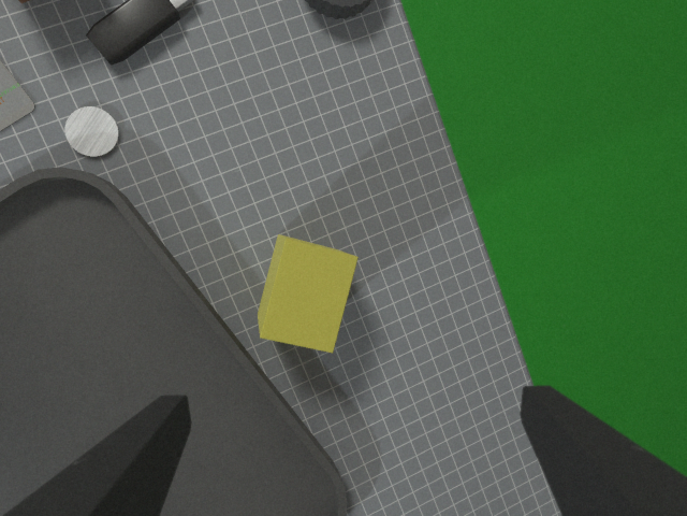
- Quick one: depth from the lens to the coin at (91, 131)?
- 22.6 cm.
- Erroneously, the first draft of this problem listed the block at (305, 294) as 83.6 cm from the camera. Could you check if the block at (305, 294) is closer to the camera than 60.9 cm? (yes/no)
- Yes.
